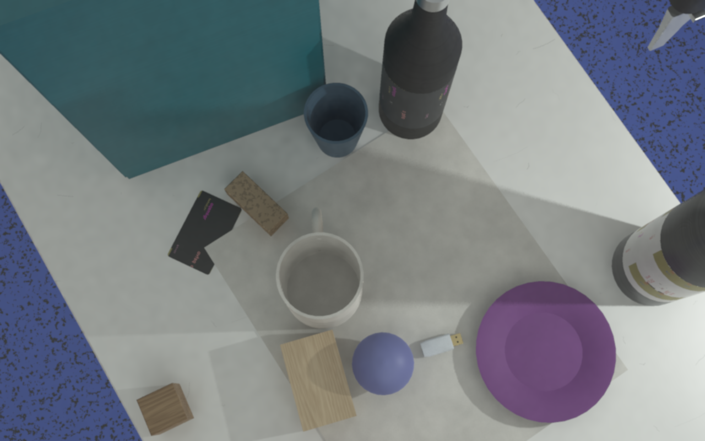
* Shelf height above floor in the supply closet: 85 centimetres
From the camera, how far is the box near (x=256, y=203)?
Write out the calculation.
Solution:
Real size: about 3.0 cm
Opposite edges: (247, 213), (266, 193)
Size in pixels = sqrt((266 - 247)^2 + (213 - 193)^2) = 28 px
Focal length: about 840 px
Distance from the camera = focal length * real size / size in pixels = 840 * 3.0 / 28 = 90.0 cm
